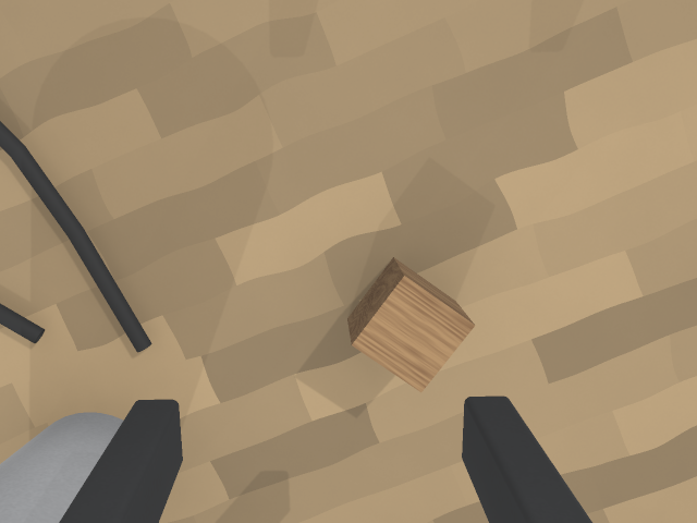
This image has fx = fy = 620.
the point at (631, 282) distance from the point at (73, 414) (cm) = 21.8
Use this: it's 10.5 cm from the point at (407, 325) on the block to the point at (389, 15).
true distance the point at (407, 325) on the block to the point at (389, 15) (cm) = 10.5
